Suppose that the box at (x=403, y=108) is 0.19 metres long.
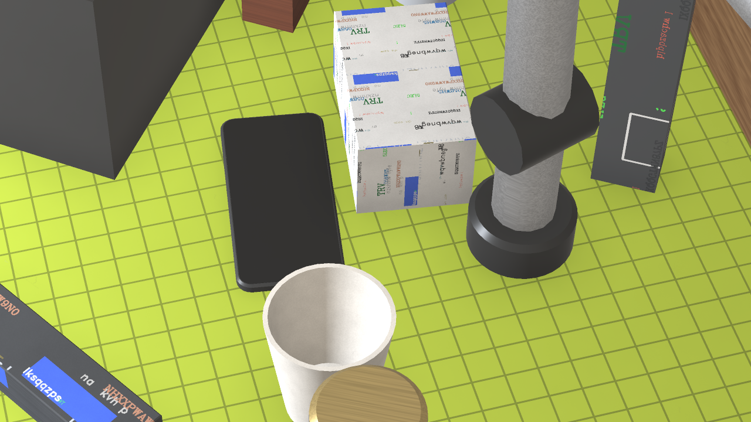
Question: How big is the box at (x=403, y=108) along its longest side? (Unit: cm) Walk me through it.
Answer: Physical size = 19.0 cm (as stated)
No estimate is needed, so the answer is 19.0 cm.
